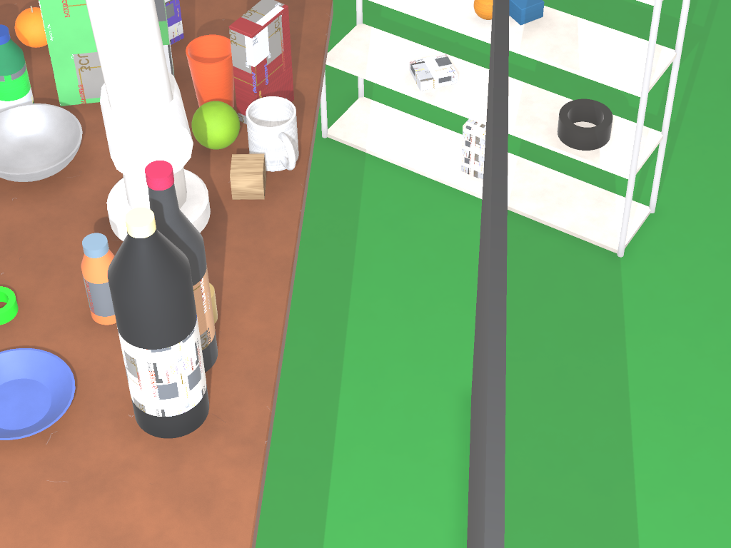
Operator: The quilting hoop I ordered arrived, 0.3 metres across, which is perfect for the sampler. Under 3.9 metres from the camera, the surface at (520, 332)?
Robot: yes
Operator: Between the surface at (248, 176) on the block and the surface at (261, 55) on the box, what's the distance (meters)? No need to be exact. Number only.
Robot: 0.2
